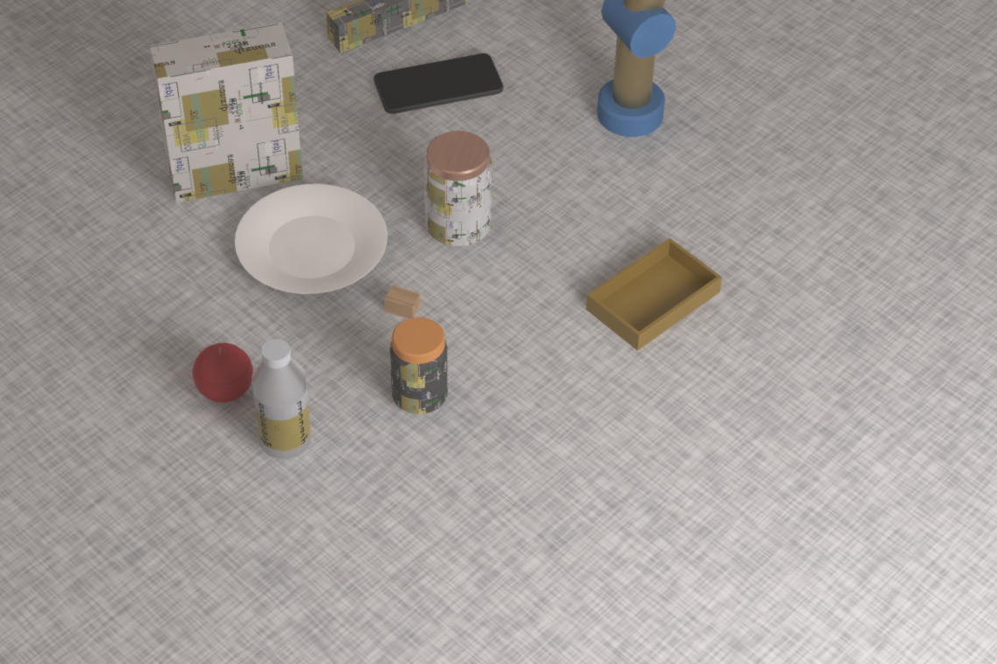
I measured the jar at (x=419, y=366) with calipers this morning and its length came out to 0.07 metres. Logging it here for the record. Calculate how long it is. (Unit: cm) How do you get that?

Real size = 7.0 cm (given)
There's nothing to calculate: the length is 7.0 cm.
